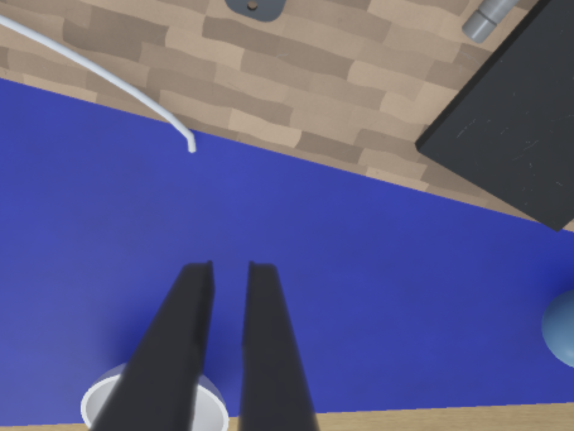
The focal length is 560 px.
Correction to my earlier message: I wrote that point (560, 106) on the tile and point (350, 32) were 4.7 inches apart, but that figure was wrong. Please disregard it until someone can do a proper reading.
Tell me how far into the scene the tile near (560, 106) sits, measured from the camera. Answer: 9.4 inches
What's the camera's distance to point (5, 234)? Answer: 11.5 inches
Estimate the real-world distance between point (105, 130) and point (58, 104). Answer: 0.9 inches
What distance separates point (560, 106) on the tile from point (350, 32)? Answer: 3.7 inches
